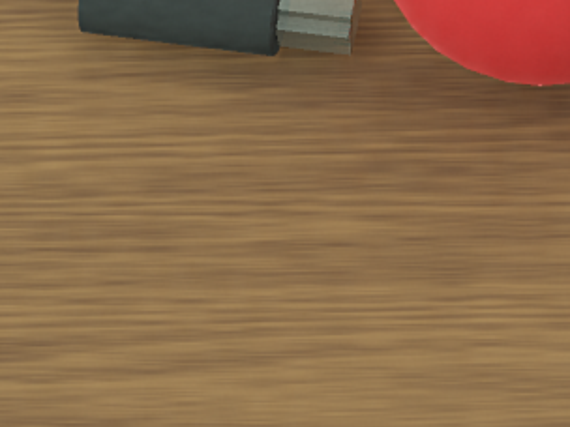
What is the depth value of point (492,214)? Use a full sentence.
Point (492,214) is at a depth of 0.841 metres.
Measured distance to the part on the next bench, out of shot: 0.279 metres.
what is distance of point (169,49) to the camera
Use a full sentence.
Measured from the camera, point (169,49) is 0.865 metres away.
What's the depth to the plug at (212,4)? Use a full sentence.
Measured from the camera, the plug at (212,4) is 0.853 metres away.
